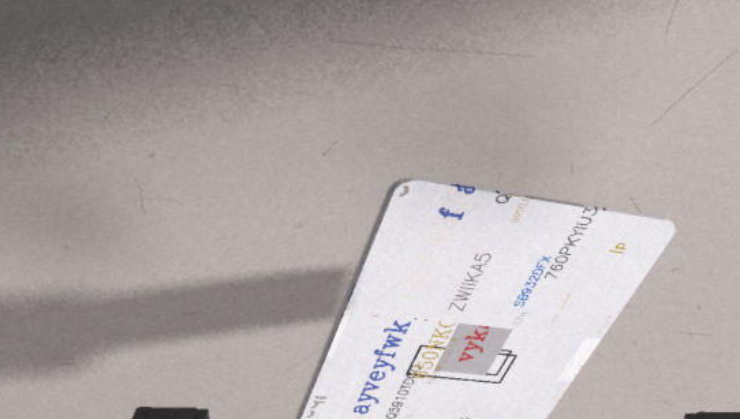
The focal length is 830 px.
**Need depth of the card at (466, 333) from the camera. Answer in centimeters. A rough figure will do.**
16

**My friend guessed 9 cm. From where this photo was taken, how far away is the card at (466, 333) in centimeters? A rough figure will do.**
16

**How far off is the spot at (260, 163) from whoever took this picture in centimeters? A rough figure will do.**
13

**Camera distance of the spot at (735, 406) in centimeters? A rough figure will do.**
19

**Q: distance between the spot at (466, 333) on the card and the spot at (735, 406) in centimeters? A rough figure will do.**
7

